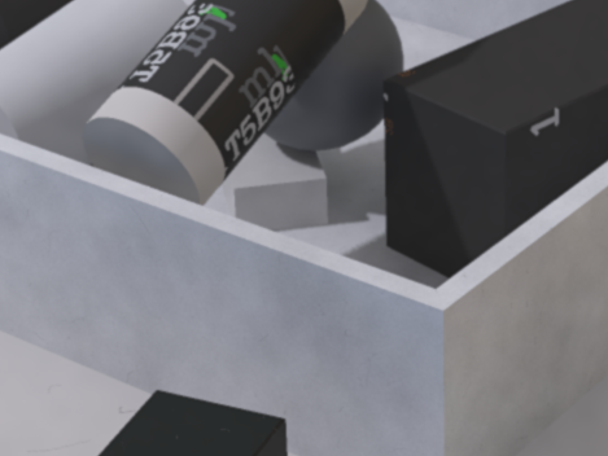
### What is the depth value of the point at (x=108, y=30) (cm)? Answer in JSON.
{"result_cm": 87}

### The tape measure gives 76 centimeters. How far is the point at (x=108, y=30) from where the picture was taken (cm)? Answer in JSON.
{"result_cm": 76}

